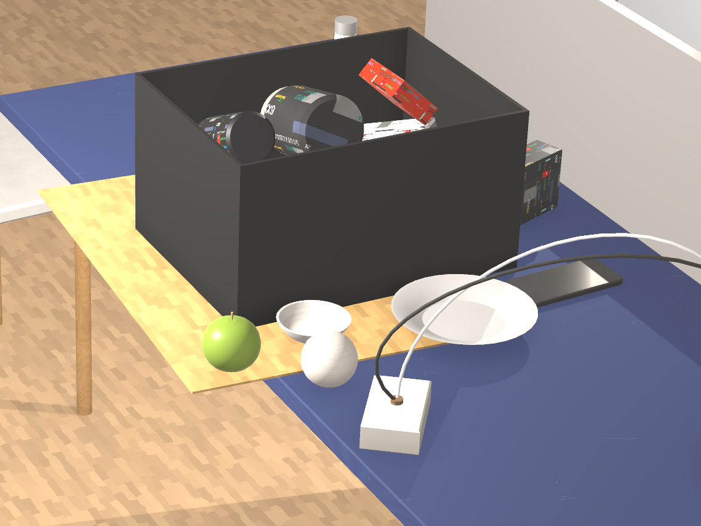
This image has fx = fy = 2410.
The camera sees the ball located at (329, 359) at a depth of 2.8 m.
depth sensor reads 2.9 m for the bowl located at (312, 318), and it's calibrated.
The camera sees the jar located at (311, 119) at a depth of 2.9 m.
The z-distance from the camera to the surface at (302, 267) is 2.9 m.
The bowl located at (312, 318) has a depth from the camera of 2.9 m.
